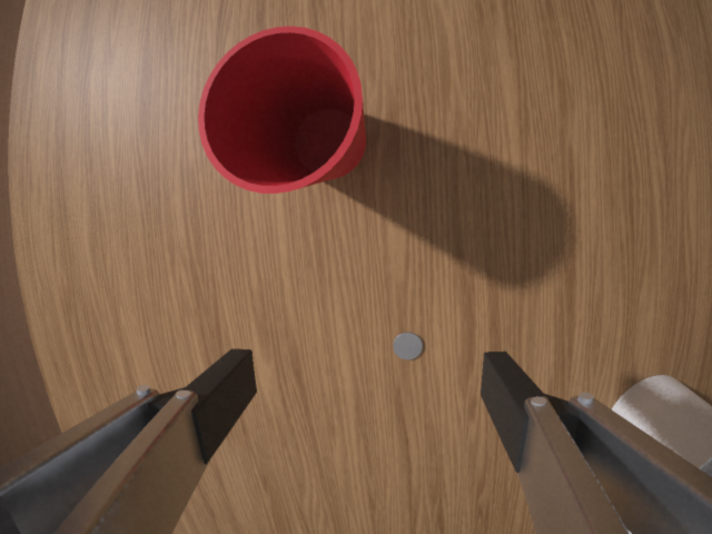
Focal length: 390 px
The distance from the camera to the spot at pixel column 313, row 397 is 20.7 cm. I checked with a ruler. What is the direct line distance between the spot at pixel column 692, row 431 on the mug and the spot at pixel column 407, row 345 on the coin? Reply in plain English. Taking depth into account, the spot at pixel column 692, row 431 on the mug and the spot at pixel column 407, row 345 on the coin are 15.1 cm apart.
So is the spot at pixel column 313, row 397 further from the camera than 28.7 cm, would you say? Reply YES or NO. NO.
